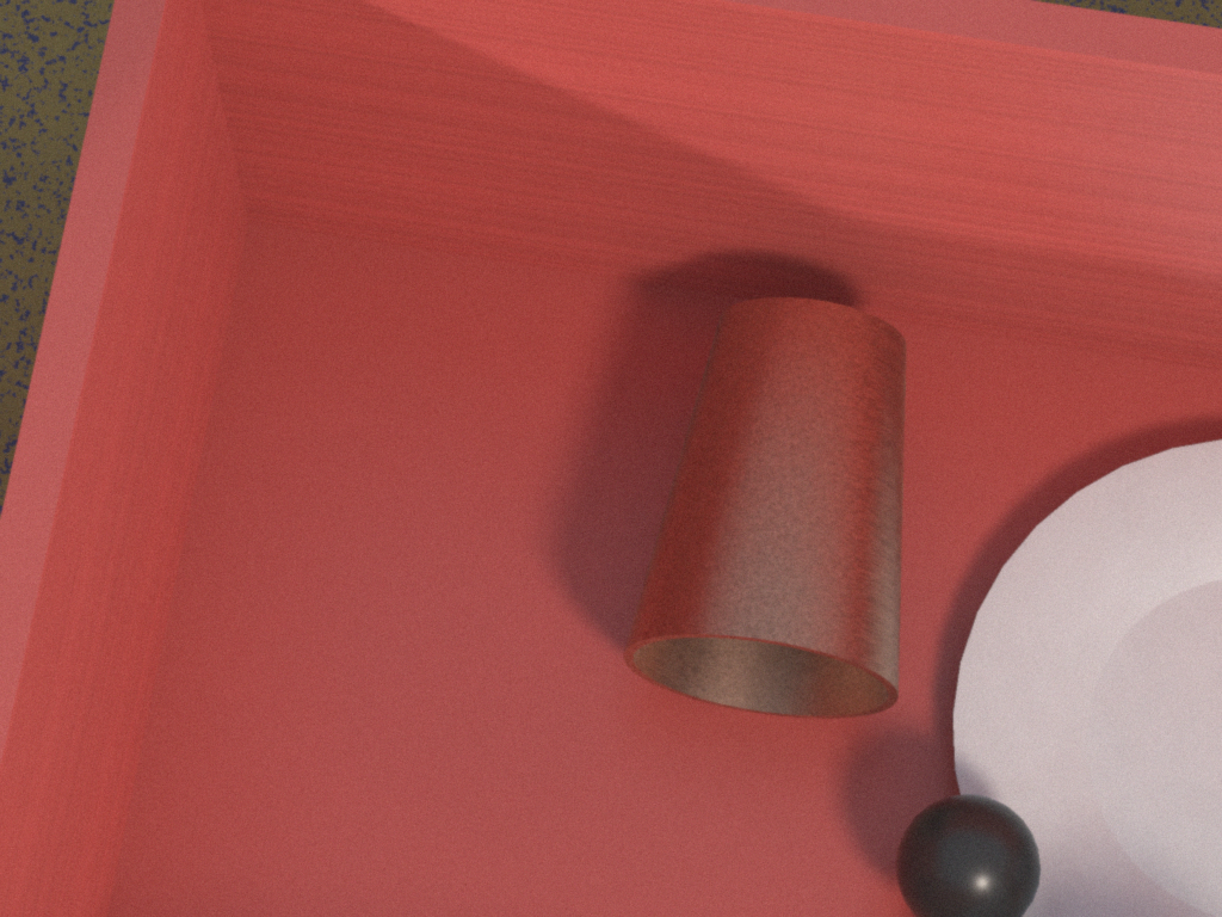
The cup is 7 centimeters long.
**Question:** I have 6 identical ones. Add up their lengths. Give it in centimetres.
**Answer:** 42 centimeters

